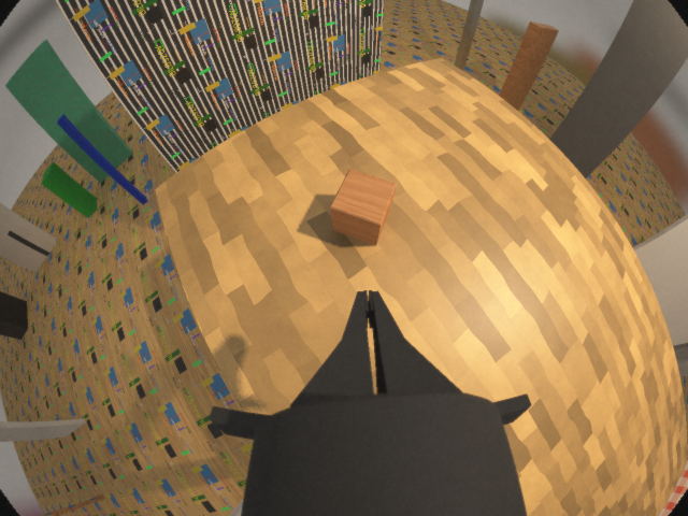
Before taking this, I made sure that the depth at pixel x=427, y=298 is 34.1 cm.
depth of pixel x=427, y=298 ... 34.1 cm
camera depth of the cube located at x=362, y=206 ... 31.5 cm
